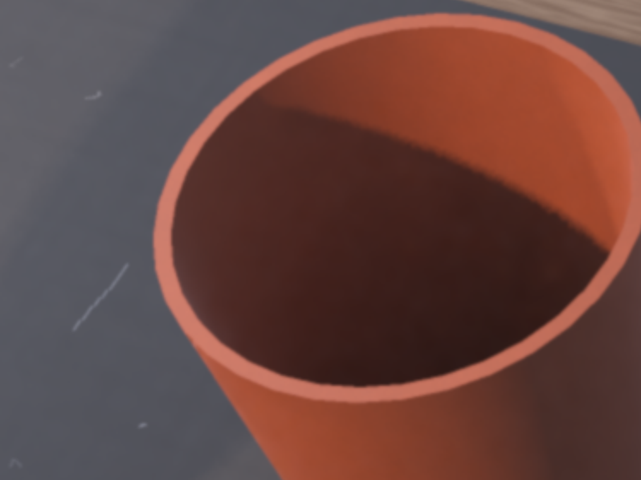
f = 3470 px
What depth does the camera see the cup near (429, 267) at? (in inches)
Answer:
25.6 inches
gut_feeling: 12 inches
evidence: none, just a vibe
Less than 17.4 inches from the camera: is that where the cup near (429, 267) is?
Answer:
no
